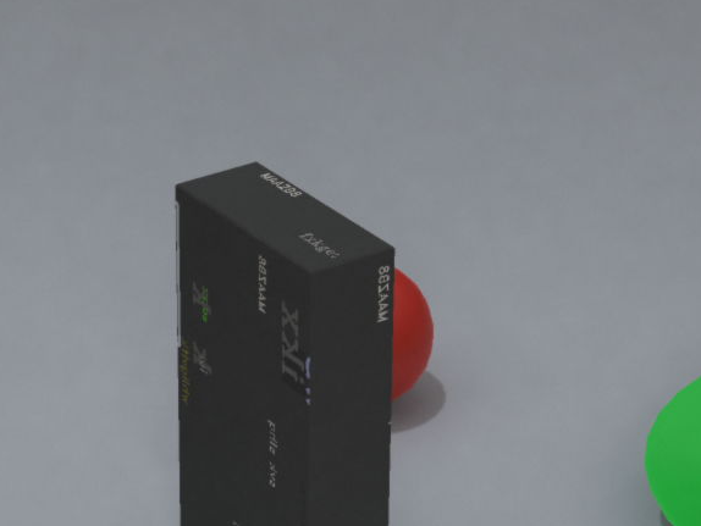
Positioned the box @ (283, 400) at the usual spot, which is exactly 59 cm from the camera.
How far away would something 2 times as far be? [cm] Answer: 118 cm.
